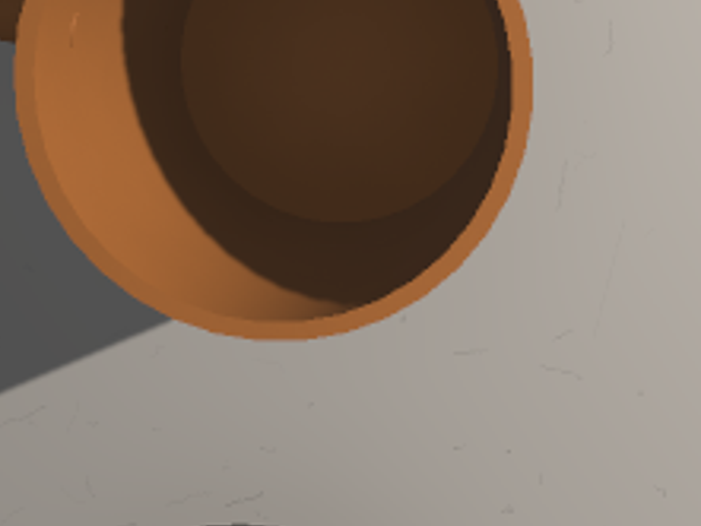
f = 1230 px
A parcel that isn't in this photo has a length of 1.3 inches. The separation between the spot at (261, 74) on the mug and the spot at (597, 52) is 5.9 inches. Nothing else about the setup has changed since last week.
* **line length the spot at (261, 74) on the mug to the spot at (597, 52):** 5.9 inches
